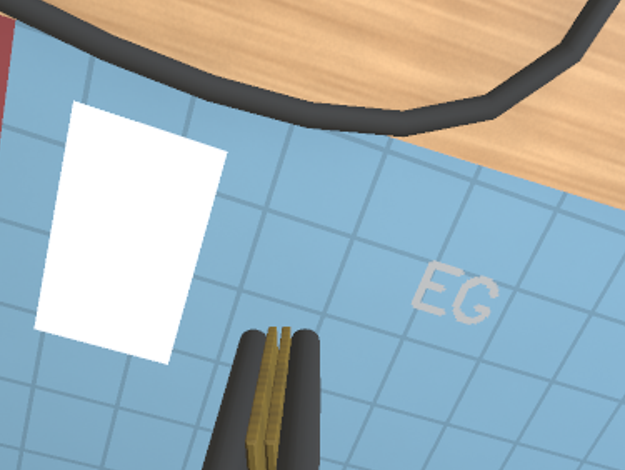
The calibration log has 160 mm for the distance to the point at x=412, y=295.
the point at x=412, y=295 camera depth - 160 mm
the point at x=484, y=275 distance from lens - 158 mm
